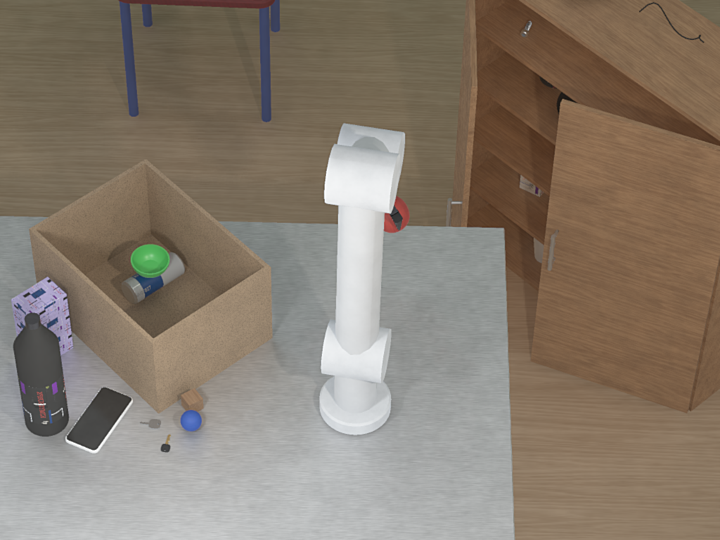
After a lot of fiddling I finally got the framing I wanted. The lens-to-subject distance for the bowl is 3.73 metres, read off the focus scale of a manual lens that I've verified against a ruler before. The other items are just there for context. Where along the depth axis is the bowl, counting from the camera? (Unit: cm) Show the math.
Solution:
Distance from the camera ~ 373.0 cm, as given
There's nothing to calculate: the depth is 373.0 cm.
